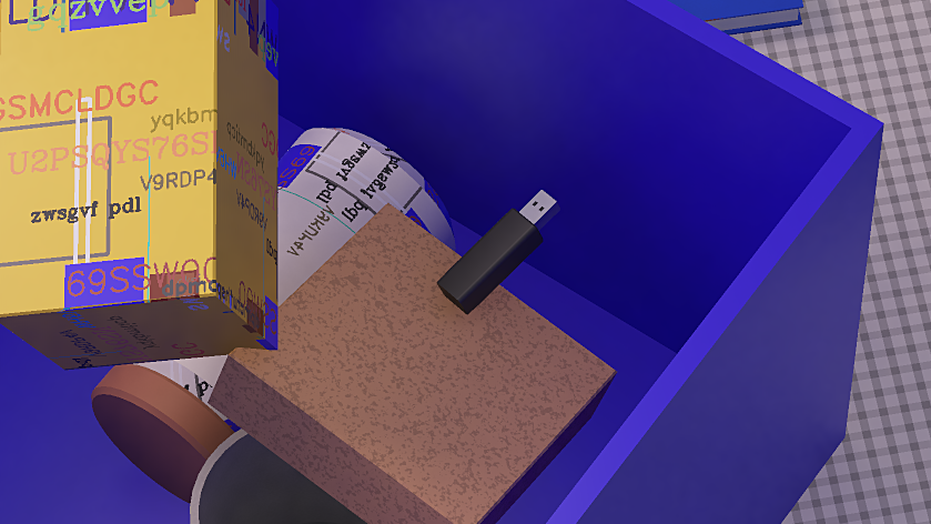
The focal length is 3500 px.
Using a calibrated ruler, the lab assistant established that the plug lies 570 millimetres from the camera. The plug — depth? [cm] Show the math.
Depth ≈ 57.0 cm, as given
No estimate is needed, so the answer is 57.0 cm.
